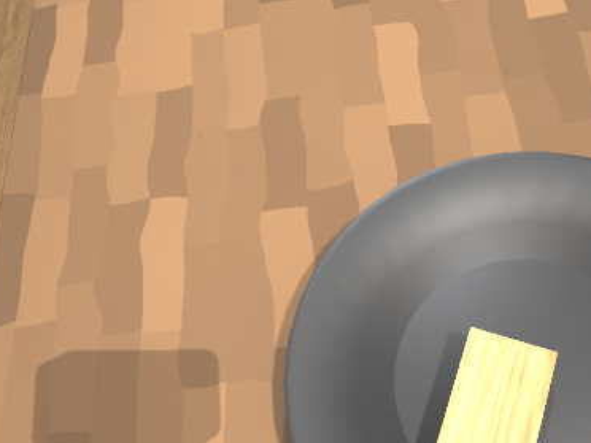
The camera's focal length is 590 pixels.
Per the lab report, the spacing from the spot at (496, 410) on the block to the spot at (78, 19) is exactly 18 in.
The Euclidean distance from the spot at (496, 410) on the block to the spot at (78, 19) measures 18 in.
